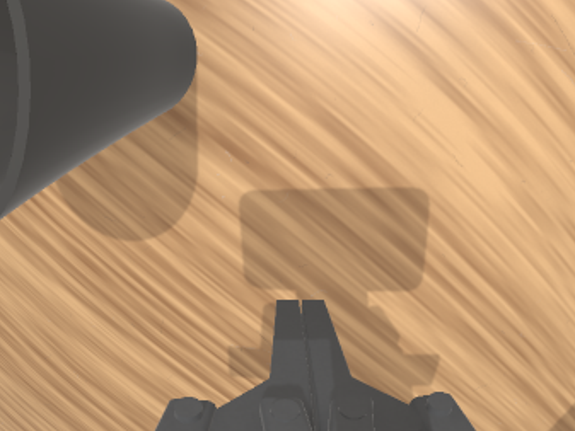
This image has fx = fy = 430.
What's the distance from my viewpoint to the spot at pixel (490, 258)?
Roughly 15.9 centimetres.
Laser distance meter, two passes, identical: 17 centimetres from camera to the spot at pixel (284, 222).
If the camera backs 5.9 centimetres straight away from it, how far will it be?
That would be 22.9 centimetres.
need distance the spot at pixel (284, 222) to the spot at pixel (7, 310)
19.4 centimetres
